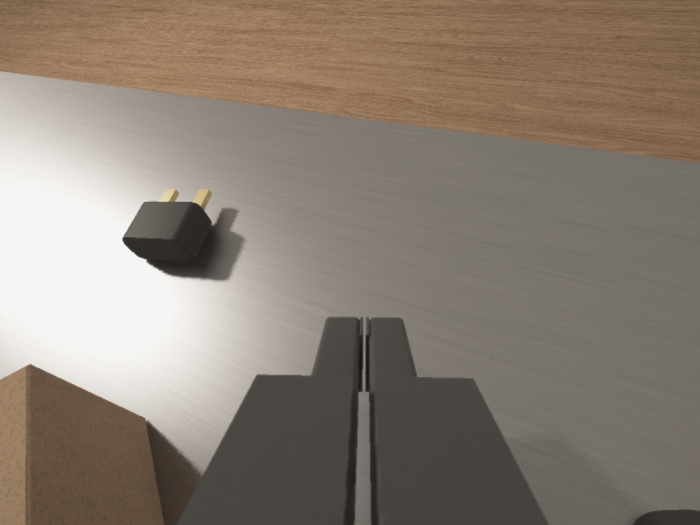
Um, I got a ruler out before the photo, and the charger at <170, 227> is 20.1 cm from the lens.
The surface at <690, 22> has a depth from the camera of 112.7 cm.
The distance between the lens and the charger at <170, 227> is 20.1 cm.
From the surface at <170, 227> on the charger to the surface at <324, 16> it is 161.7 cm.
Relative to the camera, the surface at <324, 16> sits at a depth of 156.9 cm.
